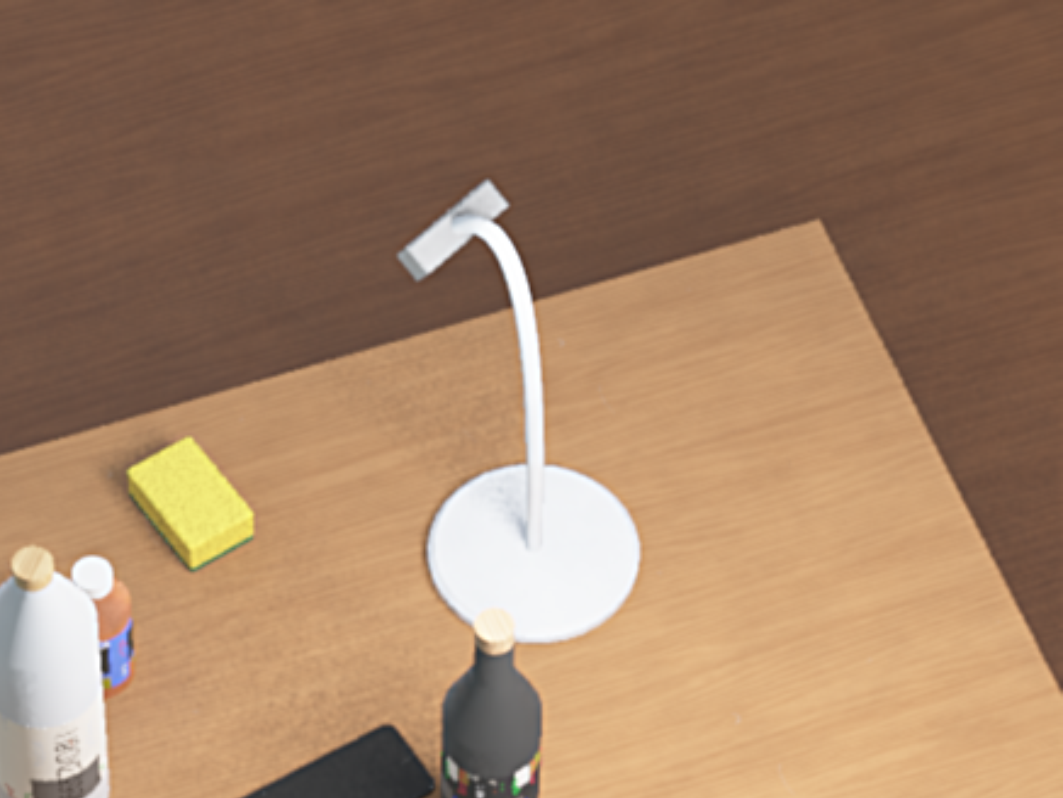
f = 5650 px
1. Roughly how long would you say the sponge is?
around 0.1 m
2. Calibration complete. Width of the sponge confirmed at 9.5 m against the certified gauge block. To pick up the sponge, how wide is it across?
About 0.07 m, going by the photo. Is 9.5 m a typo?
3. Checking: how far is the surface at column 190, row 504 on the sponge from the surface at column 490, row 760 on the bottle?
around 0.43 m
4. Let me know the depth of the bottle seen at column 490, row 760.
around 4.23 m
